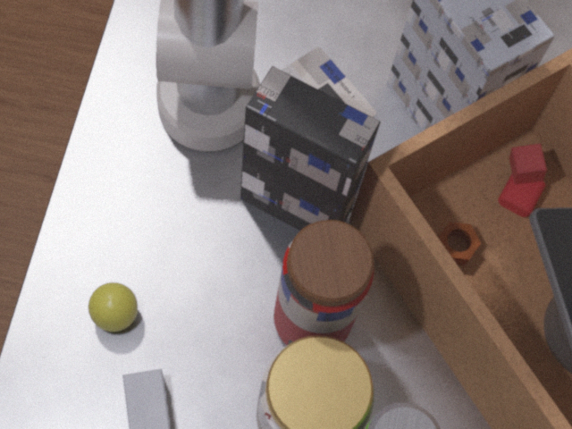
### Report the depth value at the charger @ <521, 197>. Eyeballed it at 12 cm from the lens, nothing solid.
89.1 cm

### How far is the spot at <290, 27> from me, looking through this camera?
96.5 cm

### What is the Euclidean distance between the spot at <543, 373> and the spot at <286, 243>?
23.9 cm

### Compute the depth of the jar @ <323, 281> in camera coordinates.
71.6 cm

